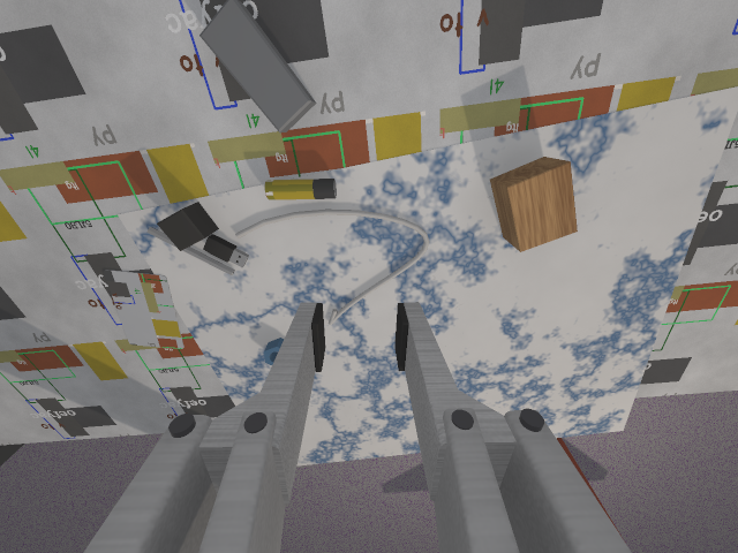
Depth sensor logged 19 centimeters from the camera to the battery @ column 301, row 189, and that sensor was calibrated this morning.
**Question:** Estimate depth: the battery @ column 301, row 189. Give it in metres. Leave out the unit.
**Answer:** 0.19

